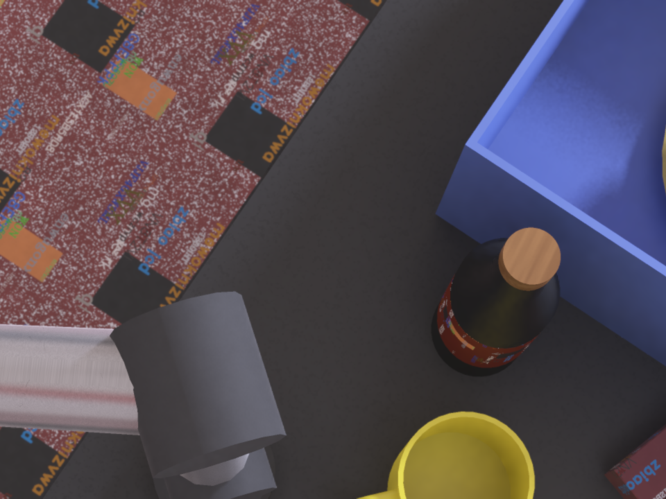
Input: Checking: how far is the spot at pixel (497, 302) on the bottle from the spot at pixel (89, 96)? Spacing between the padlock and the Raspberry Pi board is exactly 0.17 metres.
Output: 1.238 metres
